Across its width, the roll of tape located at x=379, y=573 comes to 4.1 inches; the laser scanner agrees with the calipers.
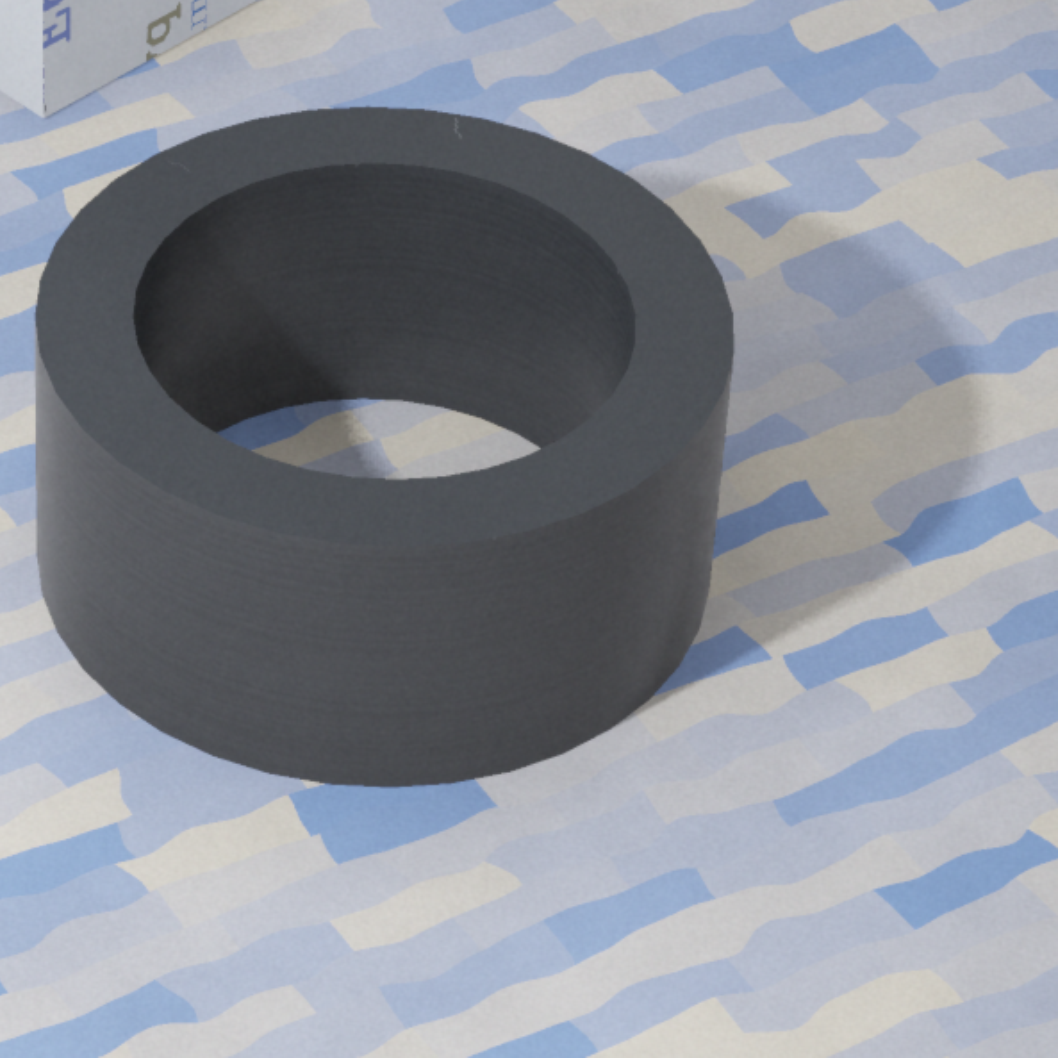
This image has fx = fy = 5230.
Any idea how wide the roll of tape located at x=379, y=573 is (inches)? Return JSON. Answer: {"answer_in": 4.1}
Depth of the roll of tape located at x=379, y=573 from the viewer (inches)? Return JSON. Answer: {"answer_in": 30}
